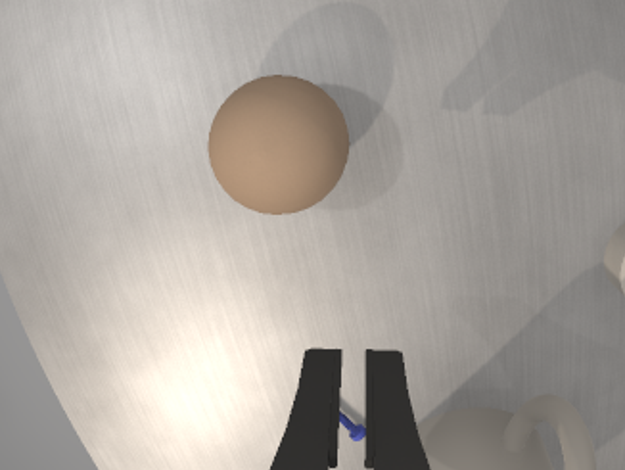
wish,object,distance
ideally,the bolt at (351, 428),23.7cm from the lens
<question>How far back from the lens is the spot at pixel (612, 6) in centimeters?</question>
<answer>Around 13.4cm</answer>
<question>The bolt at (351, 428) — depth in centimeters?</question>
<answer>Around 19.2cm</answer>
